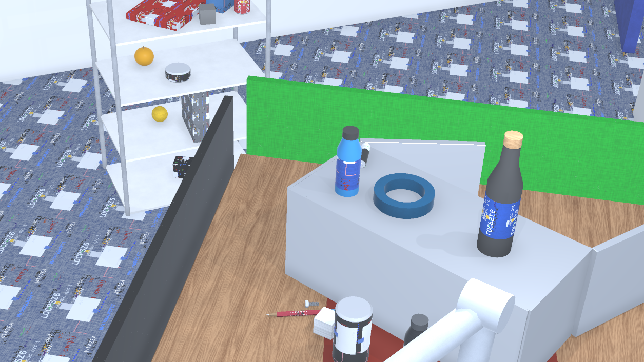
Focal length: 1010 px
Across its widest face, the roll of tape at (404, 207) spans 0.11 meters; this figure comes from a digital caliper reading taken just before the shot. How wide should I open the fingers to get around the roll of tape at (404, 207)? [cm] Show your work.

Physical size = 11.0 cm (as stated)
Answer: 11.0 cm
